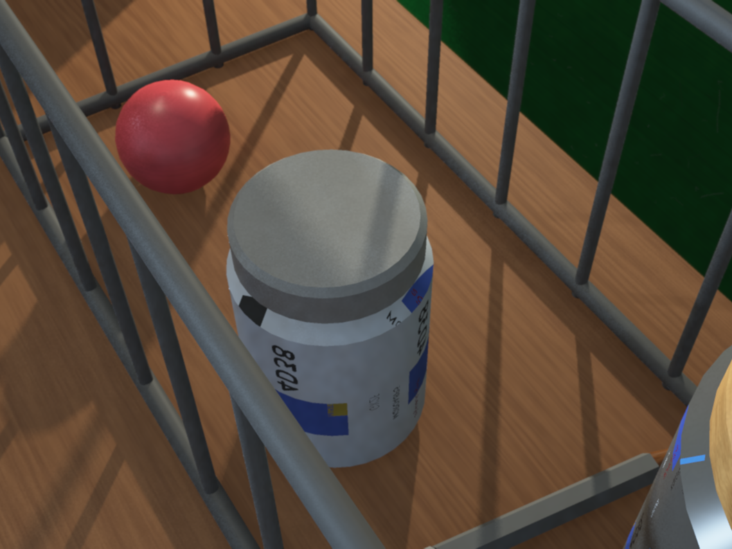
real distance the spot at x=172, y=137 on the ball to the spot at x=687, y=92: 18.3 inches
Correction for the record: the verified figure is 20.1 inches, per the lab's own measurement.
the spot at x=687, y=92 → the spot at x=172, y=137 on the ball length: 20.1 inches
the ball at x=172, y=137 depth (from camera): 16.2 inches
